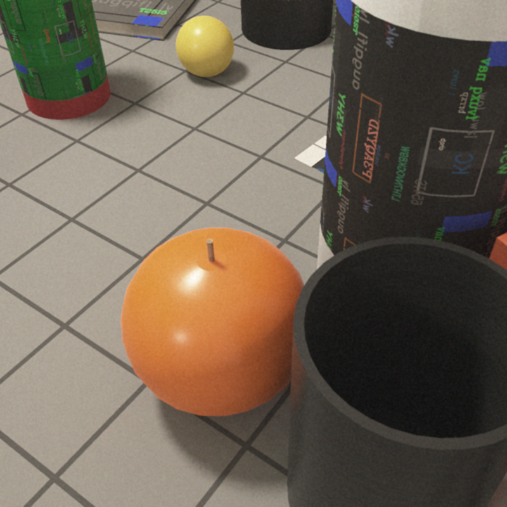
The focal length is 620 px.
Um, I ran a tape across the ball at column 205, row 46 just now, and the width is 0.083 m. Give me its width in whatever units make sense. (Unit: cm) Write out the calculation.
Actual size = 8.3 cm, as given
Answer: 8.3 cm
